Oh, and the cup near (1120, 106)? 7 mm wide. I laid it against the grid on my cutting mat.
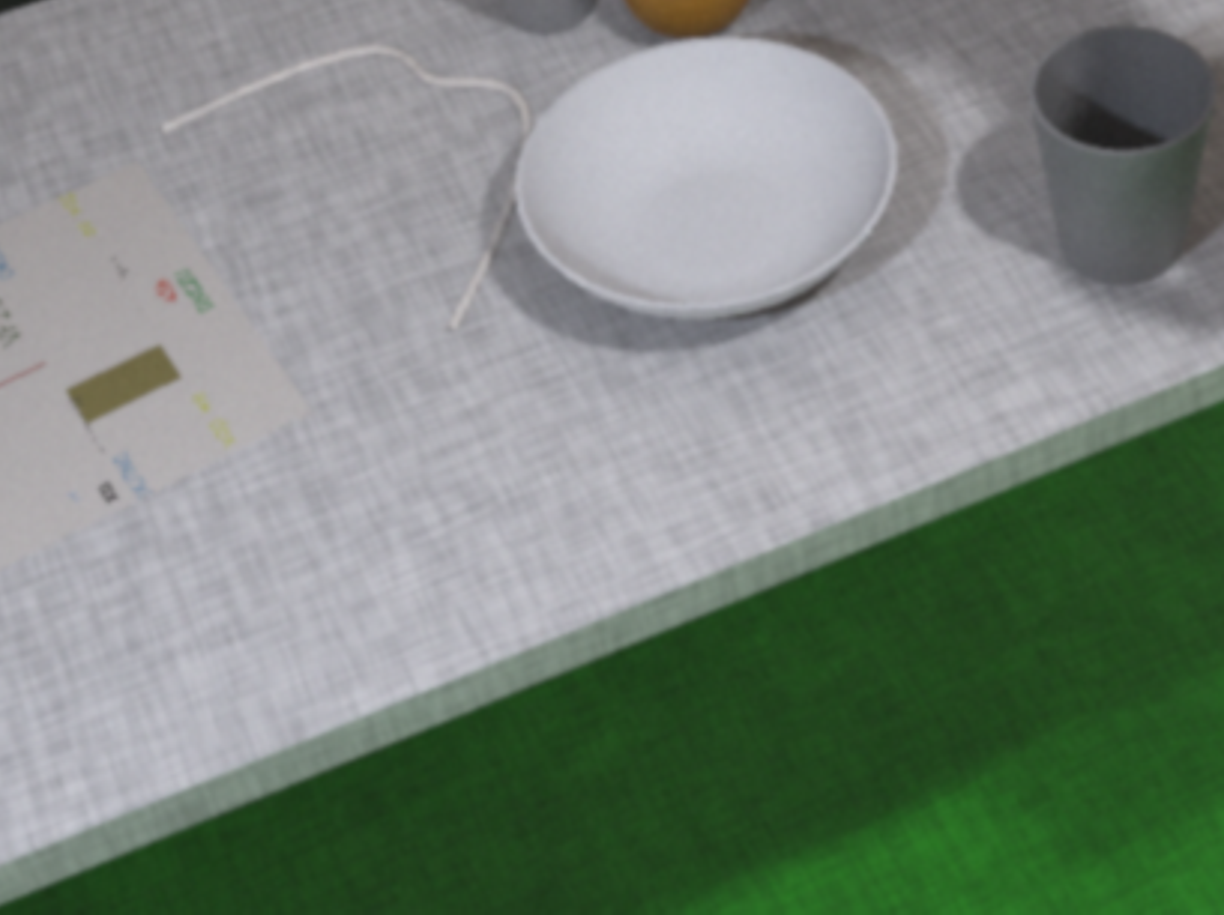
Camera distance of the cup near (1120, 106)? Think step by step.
7 mm can't be right, so I'll go by the picture.
Real span ~ 7.4 cm
Edges: (1042, 155), (1201, 155)
Span in pixels = 1201 - 1042 = 159 px
Focal length ~ 2830 px
Depth = focal length * real span / span in pixels = 2830 * 7.4 / 159 = 131.7 cm
